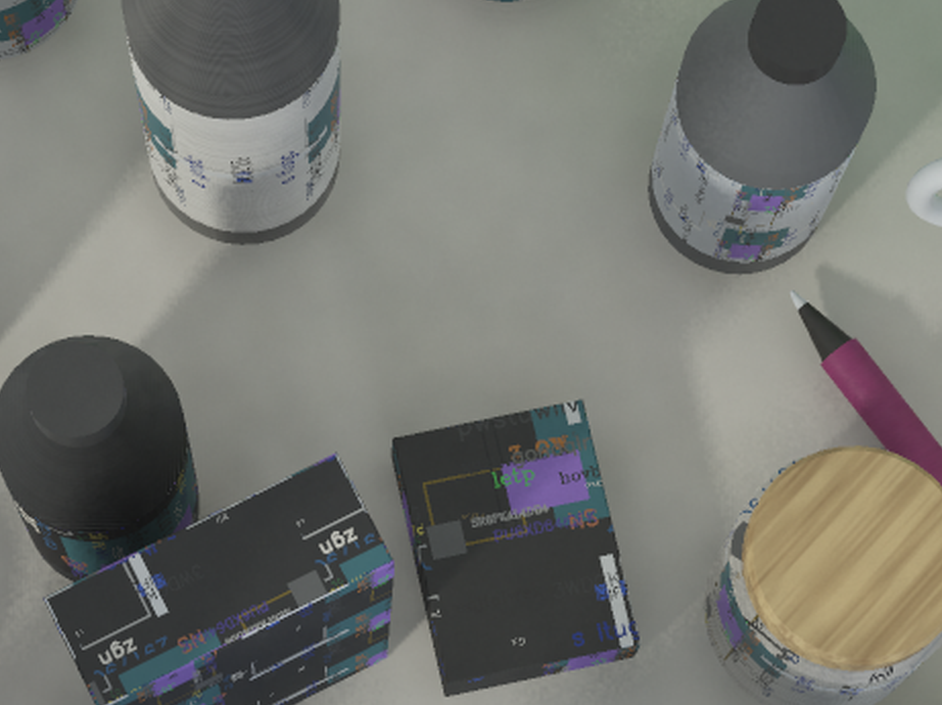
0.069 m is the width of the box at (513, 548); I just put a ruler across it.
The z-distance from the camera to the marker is 1.095 m.
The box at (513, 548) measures 0.069 m across.
